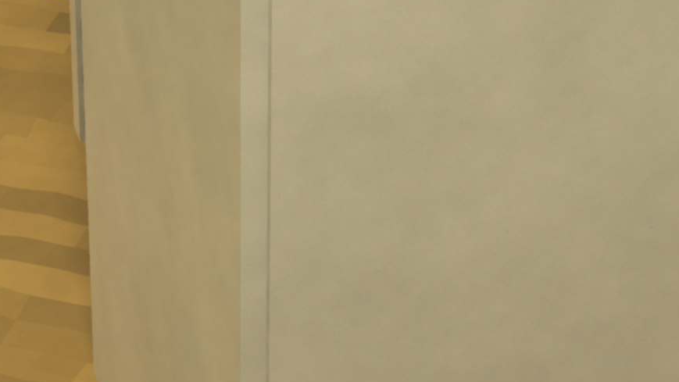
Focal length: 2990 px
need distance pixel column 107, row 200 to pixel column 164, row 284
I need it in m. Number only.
0.094
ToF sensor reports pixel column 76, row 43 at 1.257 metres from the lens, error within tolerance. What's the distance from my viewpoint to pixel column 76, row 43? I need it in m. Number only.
1.257
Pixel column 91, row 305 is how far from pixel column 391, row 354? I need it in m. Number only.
0.324
